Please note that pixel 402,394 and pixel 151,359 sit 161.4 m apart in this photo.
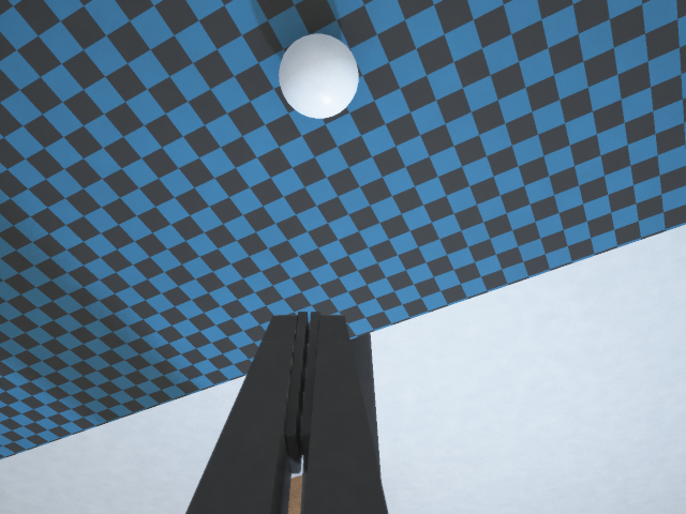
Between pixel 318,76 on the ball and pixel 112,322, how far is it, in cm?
Approx. 20.7 cm
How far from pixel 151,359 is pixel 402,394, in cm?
I think there's been a mix-up: it looks like 161.4 cm, not 161.4 m.
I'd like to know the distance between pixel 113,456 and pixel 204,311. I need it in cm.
Approx. 216.7 cm
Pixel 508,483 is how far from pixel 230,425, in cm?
Approx. 253.7 cm
